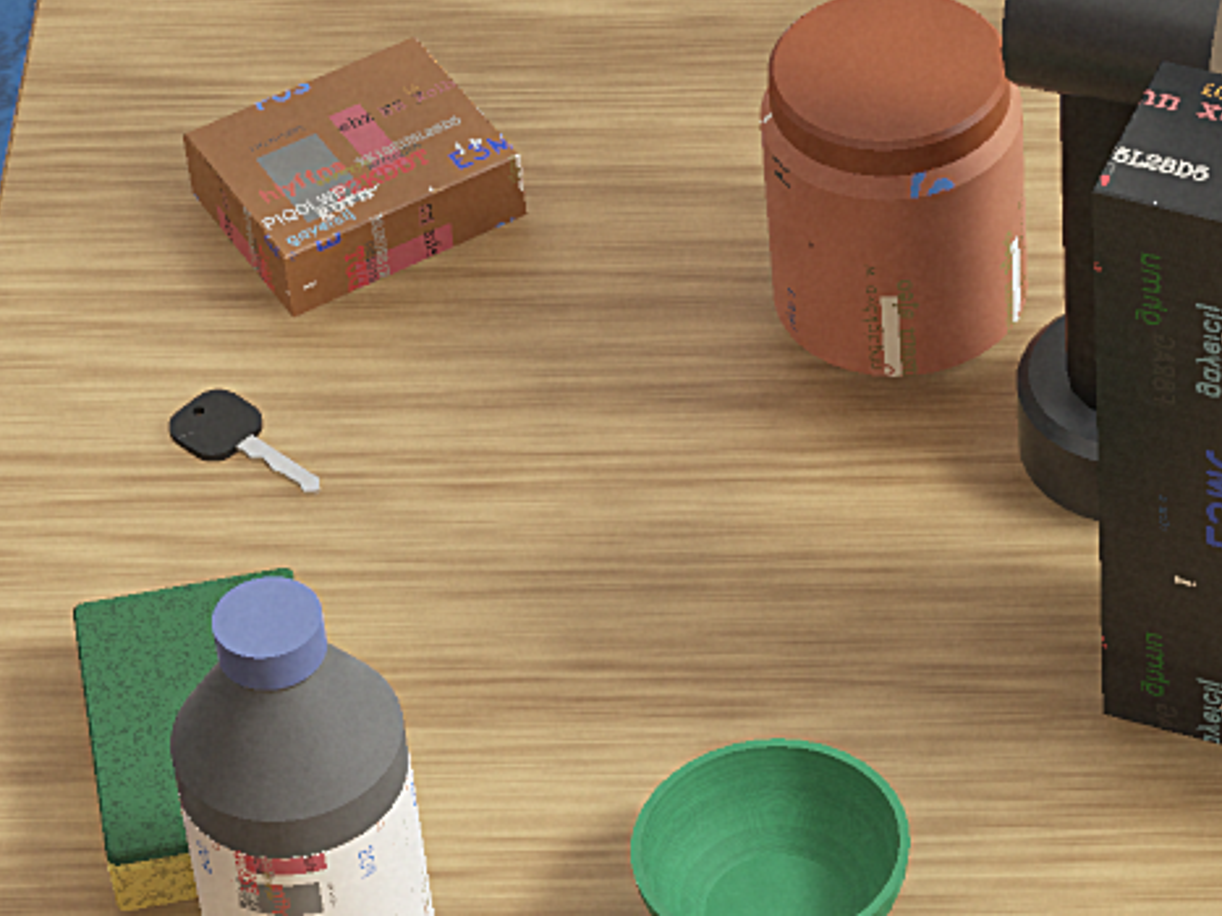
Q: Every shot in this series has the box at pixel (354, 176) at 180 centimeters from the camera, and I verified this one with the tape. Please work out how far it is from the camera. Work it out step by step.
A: Depth = 180.0 cm (as stated)
So the depth is 180.0 cm.
